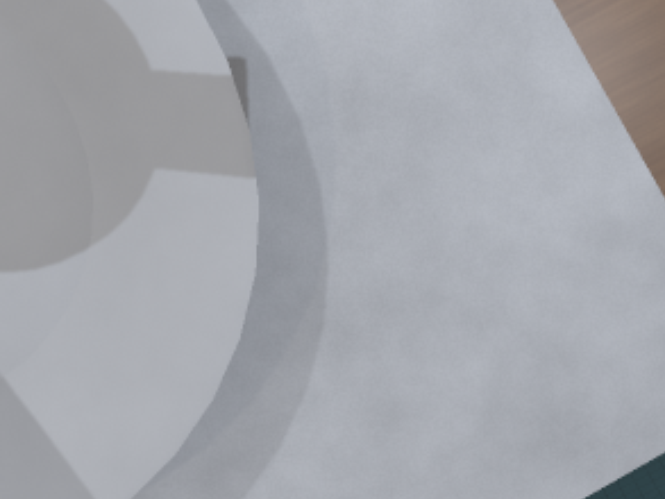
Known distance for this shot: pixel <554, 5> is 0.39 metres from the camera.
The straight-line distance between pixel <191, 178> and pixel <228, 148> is 0.016 metres.
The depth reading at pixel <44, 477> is 0.411 metres.
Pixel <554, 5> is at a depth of 0.39 metres.
